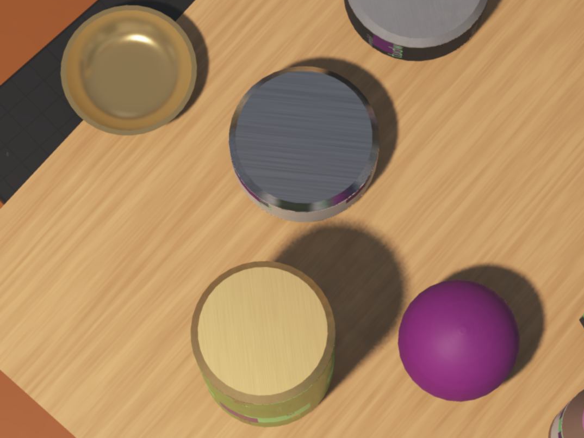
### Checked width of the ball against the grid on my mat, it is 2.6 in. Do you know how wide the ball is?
2.6 in.

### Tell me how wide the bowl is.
3.1 in.

